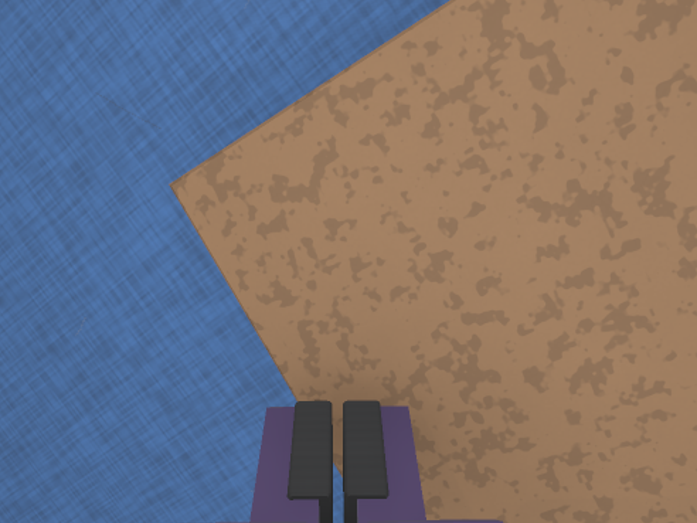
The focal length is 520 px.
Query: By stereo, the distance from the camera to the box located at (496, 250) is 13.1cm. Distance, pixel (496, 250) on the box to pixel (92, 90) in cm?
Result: 16.3cm
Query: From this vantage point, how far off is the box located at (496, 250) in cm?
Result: 13.1cm
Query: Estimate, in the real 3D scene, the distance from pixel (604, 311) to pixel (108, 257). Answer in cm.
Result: 18cm
